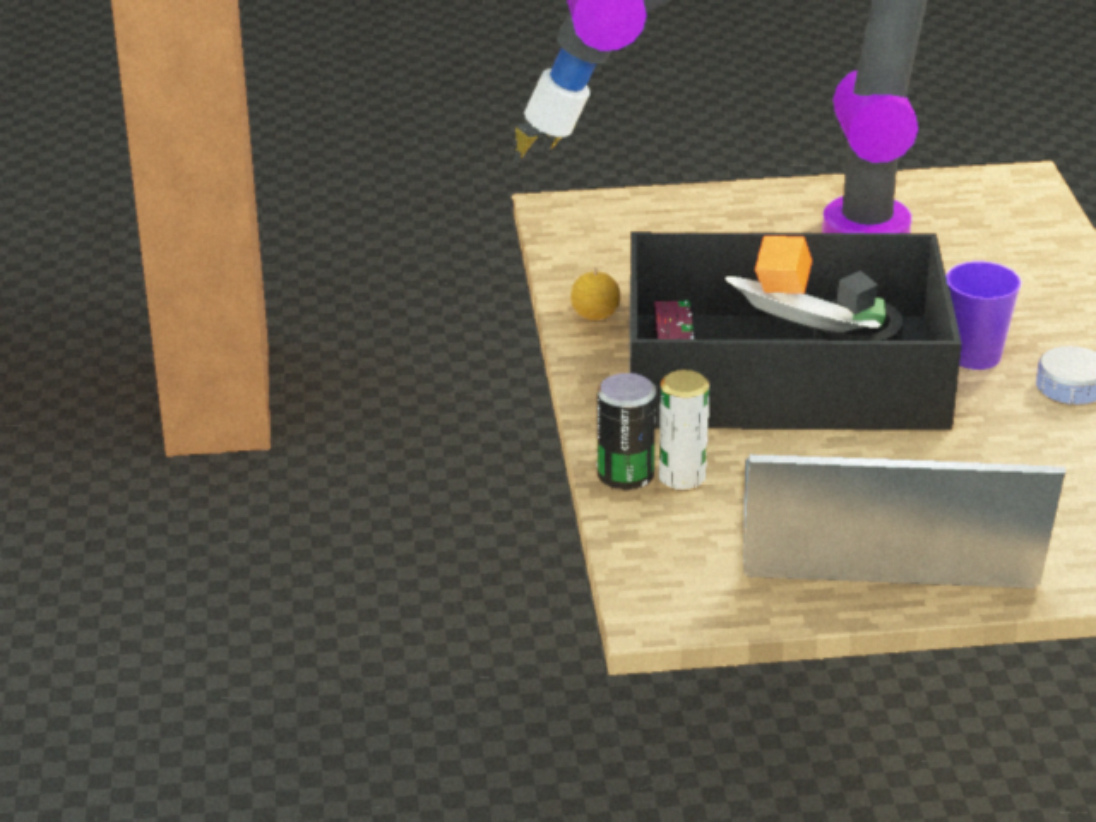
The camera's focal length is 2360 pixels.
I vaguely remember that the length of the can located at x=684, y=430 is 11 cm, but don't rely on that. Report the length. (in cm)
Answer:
14 cm
